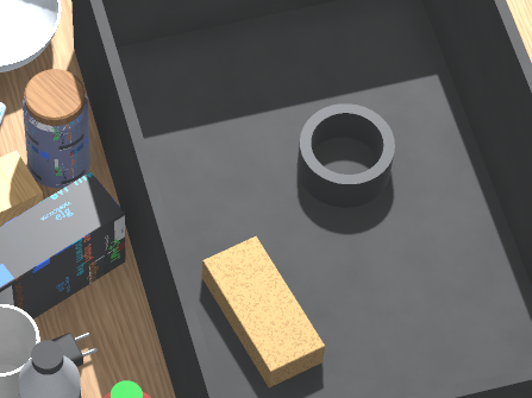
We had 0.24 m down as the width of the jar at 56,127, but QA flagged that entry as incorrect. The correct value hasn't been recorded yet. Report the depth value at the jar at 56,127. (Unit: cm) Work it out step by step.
Real span ≈ 6.4 cm
Edges: (25, 130), (88, 126)
Span in the image = √((88 − 25)² + (130 − 126)²) = 63 px
Focal length ≈ 2260 px
Distance = focal length × real span / span in the image = 2260 × 6.4 / 63 = 229.6 cm
